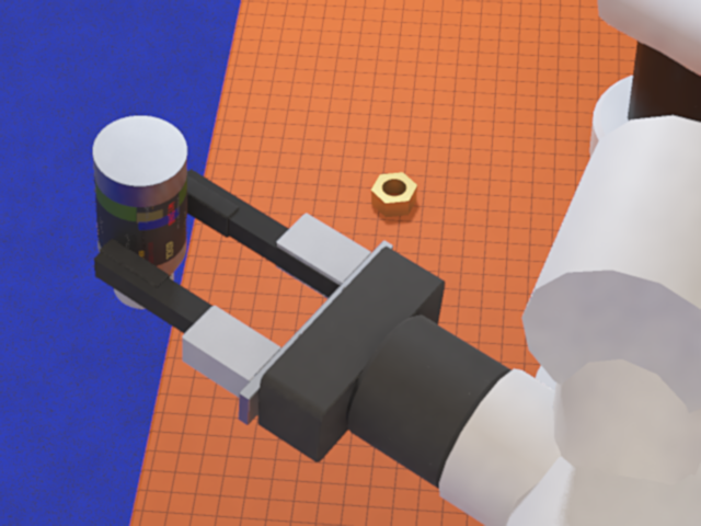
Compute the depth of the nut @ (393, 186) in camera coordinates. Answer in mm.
1219 mm
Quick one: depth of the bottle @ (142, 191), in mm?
854 mm
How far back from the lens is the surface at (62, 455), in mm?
2035 mm
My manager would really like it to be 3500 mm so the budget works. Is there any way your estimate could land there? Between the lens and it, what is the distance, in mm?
2035 mm
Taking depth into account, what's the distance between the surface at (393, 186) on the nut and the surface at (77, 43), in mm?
1356 mm
